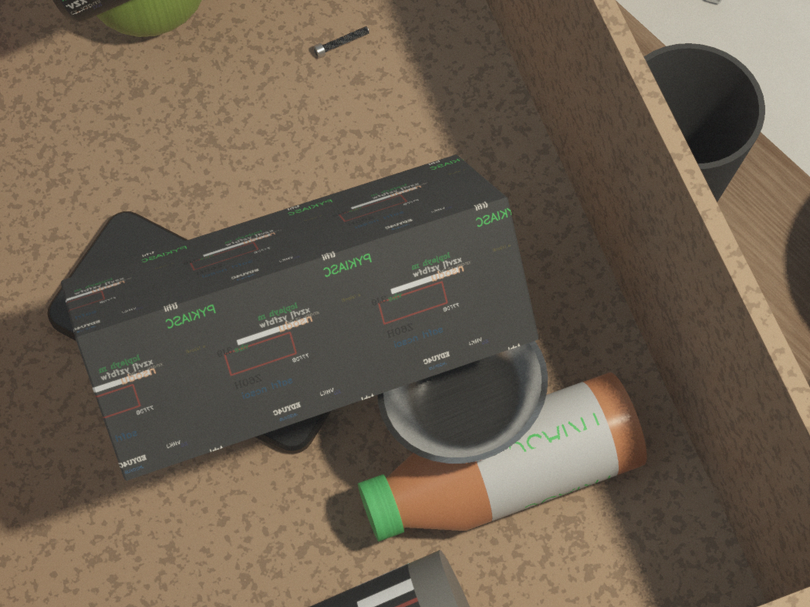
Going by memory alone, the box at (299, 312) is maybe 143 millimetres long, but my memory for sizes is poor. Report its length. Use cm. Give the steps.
Depth ~ 73.3 cm
Opposite edges: (90, 381), (516, 239)
Apparent size = sqrt((516 - 90)**2 + (381 - 239)**2) = 449 px
Focal length ~ 1680 px
True size = depth * apparent size / focal length = 73.3 * 449 / 1680 = 19.6 cm
